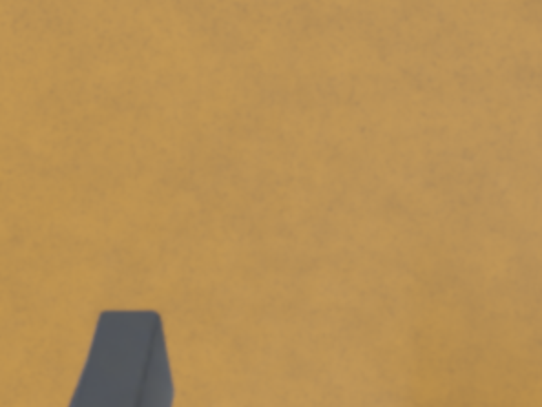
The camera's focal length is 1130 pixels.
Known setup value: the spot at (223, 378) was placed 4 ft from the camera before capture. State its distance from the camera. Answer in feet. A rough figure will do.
4 ft
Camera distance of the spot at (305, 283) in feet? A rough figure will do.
about 4 ft
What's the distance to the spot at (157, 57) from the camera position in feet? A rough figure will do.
about 3 ft
